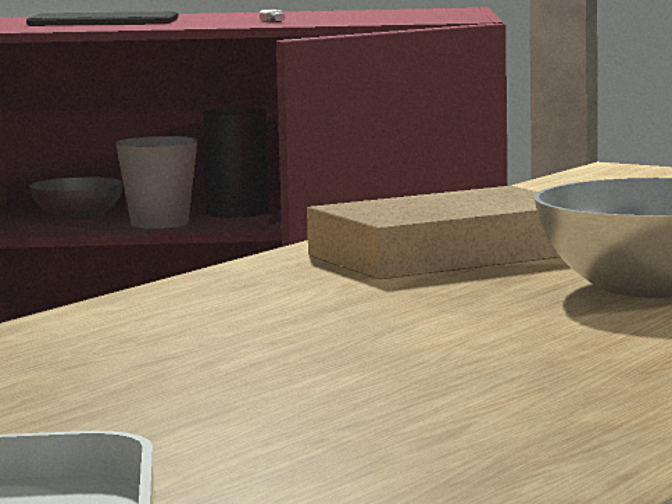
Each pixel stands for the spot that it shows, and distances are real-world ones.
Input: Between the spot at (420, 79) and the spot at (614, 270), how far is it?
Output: 978 millimetres.
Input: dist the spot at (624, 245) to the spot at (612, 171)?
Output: 554 millimetres.
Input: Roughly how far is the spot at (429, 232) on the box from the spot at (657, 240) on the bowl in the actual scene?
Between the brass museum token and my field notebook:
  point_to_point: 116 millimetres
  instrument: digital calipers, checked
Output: 184 millimetres.
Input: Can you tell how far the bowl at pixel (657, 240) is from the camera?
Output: 1338 millimetres.
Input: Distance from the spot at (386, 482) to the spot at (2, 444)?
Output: 167 millimetres.
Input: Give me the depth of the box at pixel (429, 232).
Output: 1472 millimetres.
